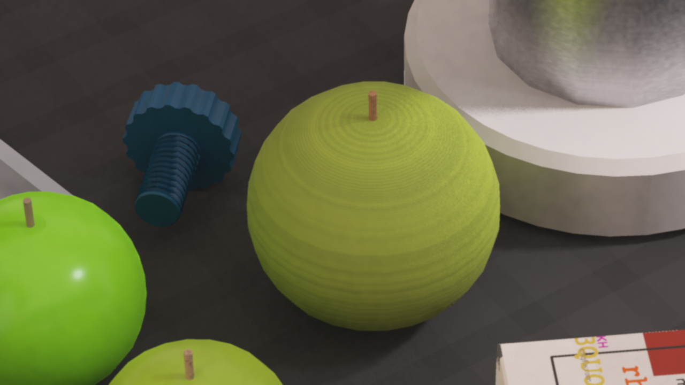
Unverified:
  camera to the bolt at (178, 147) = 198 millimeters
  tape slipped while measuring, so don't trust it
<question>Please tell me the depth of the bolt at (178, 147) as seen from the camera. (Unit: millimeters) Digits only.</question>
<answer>811</answer>
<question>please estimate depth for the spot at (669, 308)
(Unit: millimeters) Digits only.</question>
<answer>790</answer>
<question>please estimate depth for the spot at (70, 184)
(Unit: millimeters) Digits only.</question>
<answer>837</answer>
